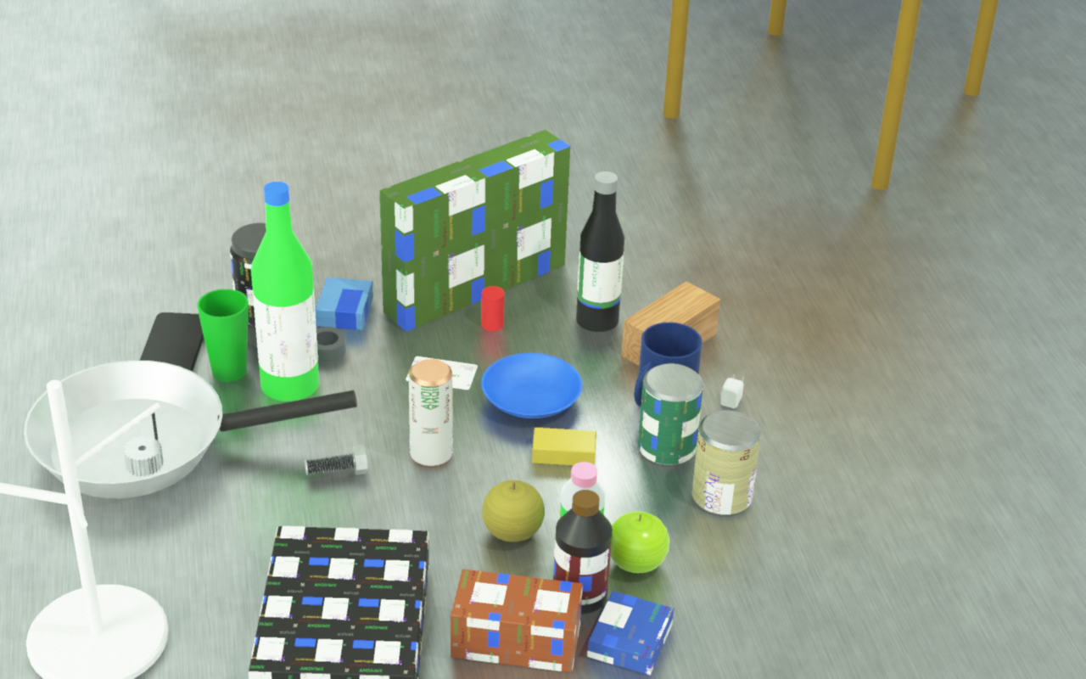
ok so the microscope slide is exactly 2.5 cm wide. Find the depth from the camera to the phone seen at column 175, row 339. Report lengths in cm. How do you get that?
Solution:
Physical size ≈ 7.4 cm
Opposite edges: (150, 333), (201, 344)
Size in the image = √((201 − 150)² + (344 − 333)²) = 52 px
Focal length ≈ 1730 px
Depth = focal length × physical size ÷ size in the image = 1730 × 7.4 ÷ 52 = 246.2 cm
